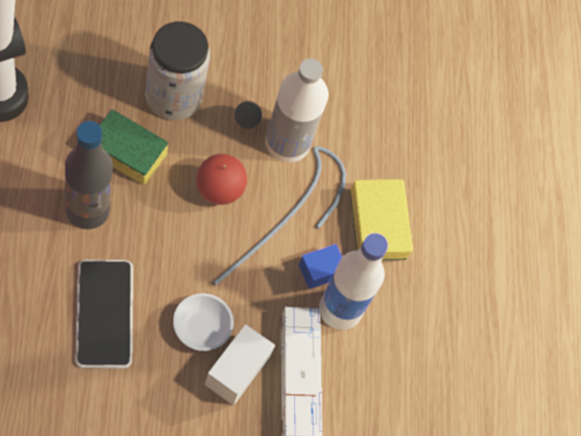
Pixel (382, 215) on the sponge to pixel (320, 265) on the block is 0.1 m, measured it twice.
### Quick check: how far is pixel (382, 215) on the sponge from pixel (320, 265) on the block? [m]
0.1 m.

